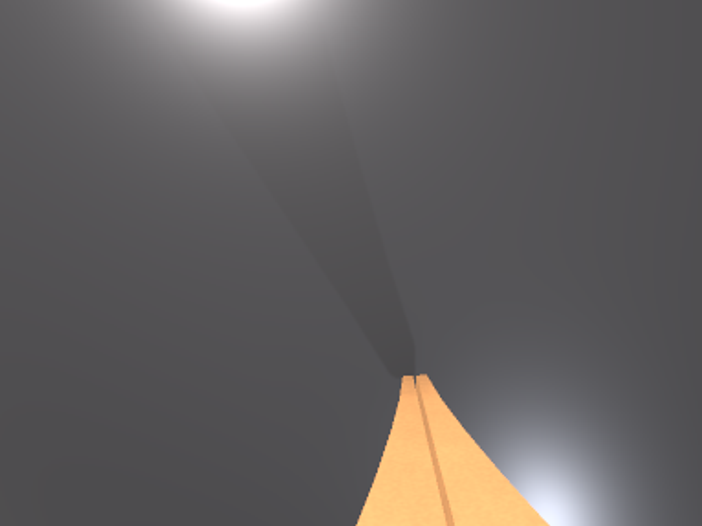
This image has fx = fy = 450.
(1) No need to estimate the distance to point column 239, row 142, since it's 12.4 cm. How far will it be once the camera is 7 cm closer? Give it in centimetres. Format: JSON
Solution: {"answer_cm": 5.4}
